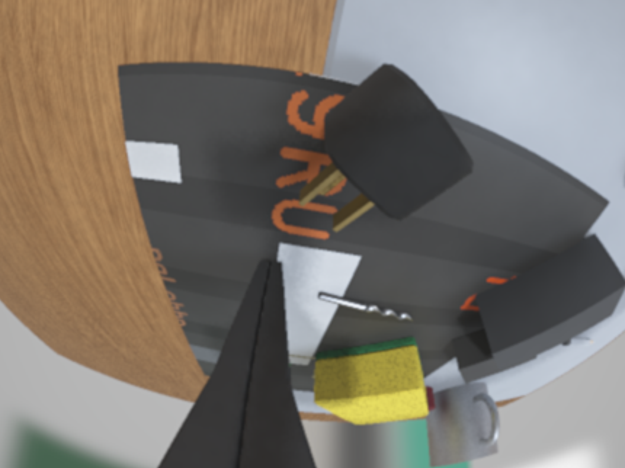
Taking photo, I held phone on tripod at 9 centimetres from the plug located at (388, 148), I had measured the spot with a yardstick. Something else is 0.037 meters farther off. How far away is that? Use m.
0.127 meters
